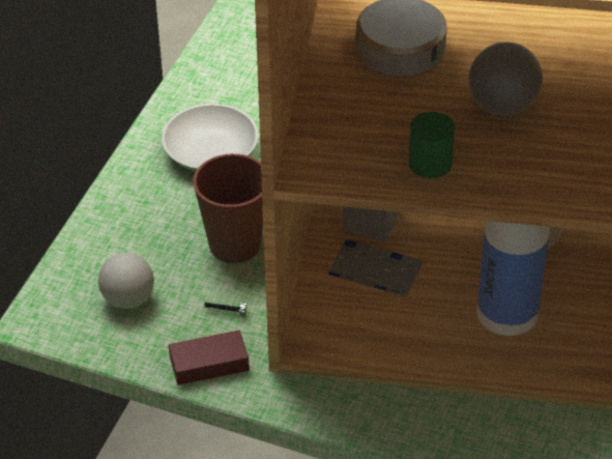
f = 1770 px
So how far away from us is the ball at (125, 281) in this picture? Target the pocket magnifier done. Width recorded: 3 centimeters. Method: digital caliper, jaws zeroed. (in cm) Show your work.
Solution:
Actual span ≈ 5.5 cm
Opposite edges: (98, 280), (153, 280)
Span in pixels = 153 - 98 = 55 px
Distance from the camera = focal length × actual span / span in pixels = 1770 × 5.5 / 55 = 177.0 cm
